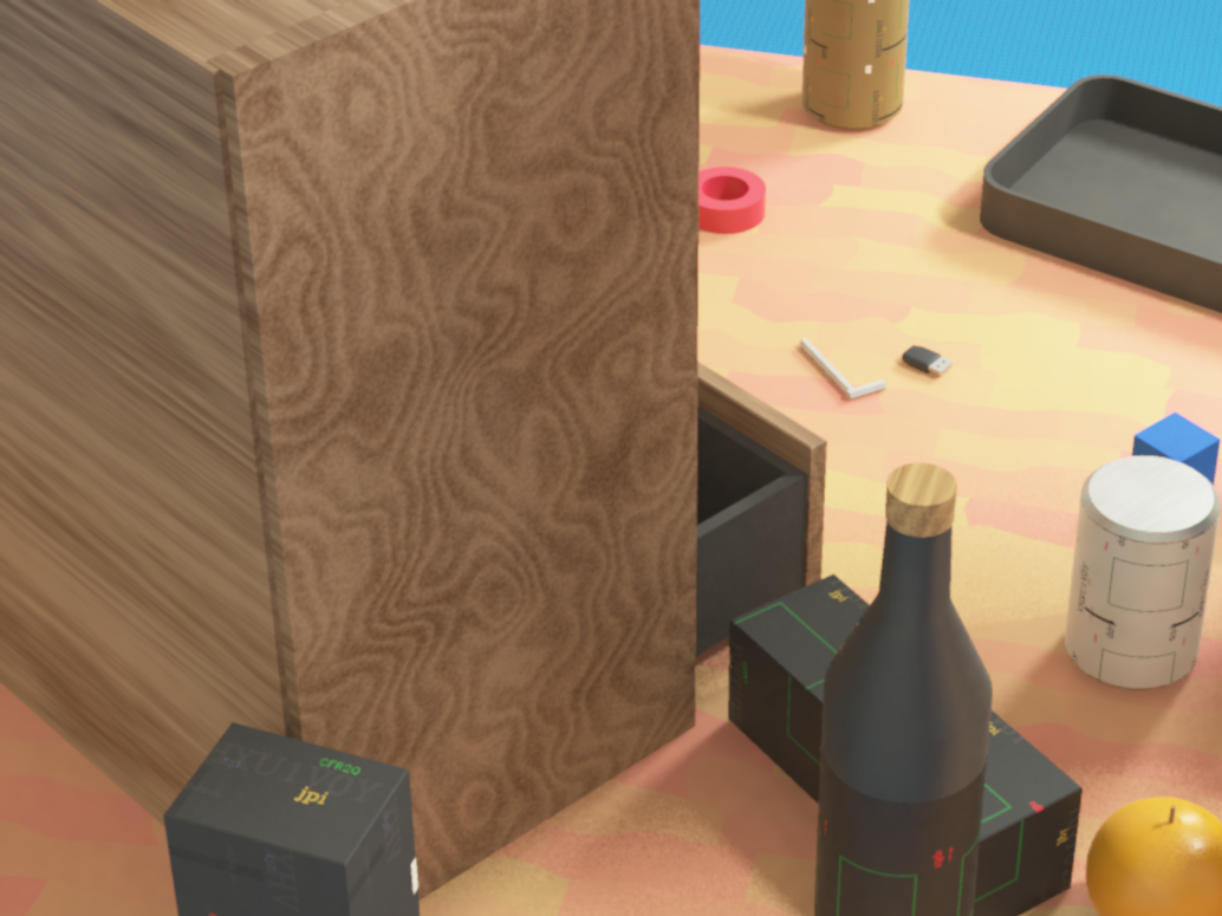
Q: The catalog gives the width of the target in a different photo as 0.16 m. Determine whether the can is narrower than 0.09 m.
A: Yes.
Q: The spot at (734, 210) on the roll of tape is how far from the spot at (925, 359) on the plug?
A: 0.2 m.
